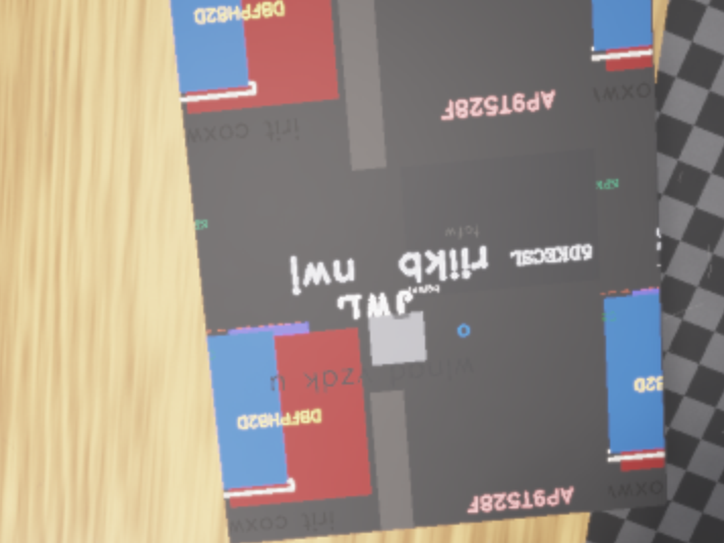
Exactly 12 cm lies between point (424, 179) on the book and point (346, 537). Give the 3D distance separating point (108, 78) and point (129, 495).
13 cm
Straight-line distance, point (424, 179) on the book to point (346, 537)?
12 cm
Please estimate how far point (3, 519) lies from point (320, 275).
13 cm
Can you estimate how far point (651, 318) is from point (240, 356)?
12 cm
